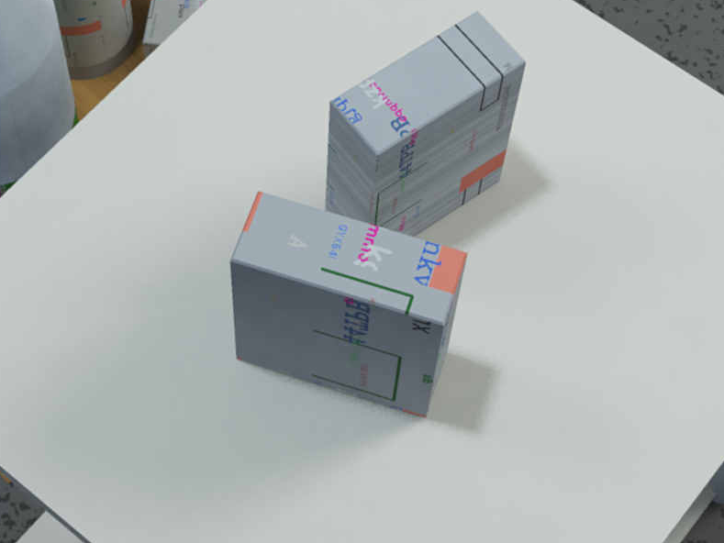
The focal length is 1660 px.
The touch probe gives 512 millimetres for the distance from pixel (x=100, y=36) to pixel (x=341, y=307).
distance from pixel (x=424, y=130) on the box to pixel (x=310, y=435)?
121 millimetres
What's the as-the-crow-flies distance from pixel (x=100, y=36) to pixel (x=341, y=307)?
512 millimetres
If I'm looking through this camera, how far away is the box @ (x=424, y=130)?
573 millimetres
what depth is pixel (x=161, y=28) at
1027 millimetres
